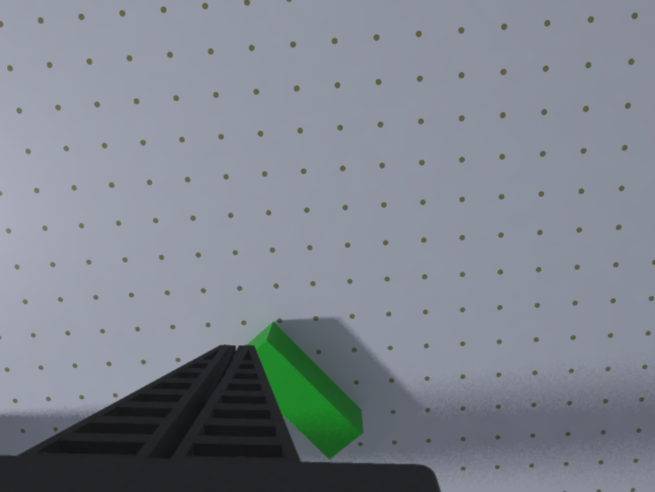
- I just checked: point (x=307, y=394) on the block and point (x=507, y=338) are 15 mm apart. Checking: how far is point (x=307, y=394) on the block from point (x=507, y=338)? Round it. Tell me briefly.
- That 15 mm doesn't fit this picture. I'd estimate 15 centimeters.
